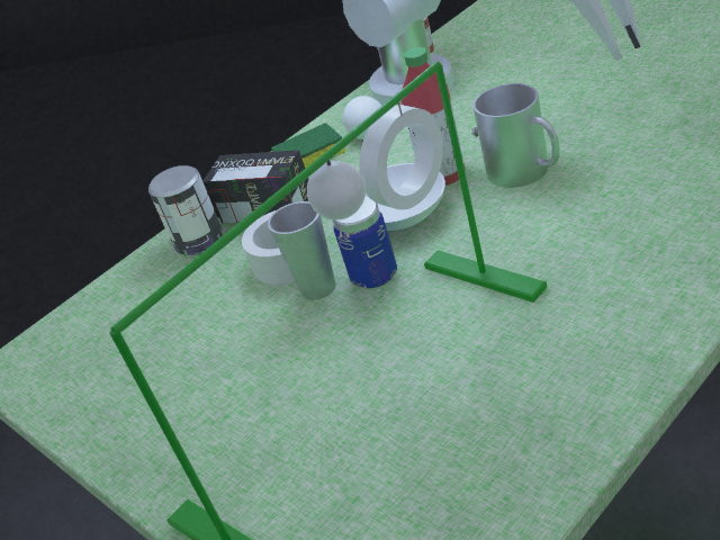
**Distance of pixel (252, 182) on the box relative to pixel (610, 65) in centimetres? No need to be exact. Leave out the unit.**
60

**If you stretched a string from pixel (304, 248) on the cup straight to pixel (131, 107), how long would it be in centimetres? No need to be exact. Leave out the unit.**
289

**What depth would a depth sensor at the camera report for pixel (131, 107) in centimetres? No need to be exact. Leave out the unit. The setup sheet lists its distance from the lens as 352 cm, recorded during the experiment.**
352

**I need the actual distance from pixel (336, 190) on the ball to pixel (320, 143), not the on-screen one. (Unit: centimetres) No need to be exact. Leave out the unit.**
54

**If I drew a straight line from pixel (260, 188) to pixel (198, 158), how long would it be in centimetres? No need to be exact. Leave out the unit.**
190

